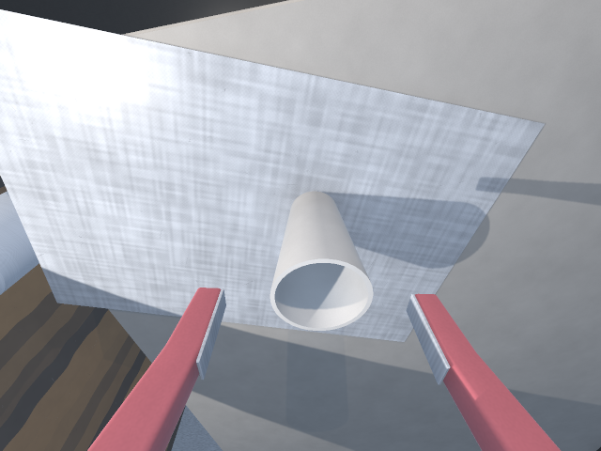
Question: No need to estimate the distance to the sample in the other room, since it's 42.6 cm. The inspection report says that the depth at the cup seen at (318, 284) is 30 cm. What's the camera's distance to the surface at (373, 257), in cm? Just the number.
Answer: 40.5

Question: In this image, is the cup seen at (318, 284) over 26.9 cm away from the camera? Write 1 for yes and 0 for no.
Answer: 1

